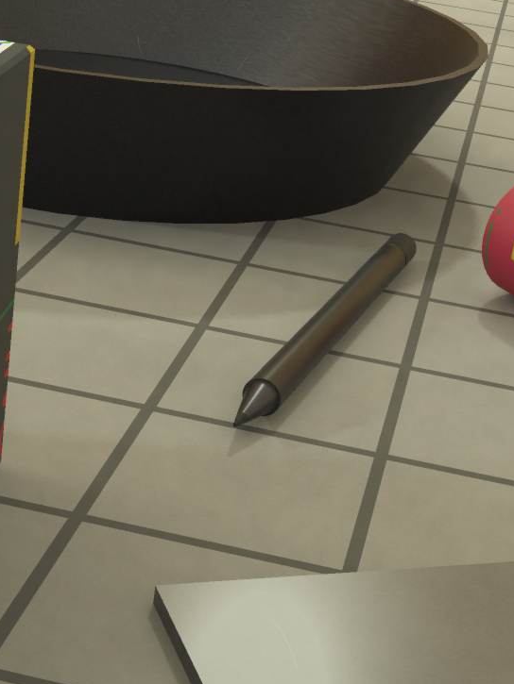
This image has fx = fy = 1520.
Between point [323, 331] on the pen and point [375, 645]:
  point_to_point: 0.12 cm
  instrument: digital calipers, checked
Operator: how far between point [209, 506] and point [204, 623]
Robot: ~0.04 m
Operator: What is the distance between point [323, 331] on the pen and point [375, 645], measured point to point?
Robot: It looks closer to 0.12 m, so I'd double-check that 0.12 cm.
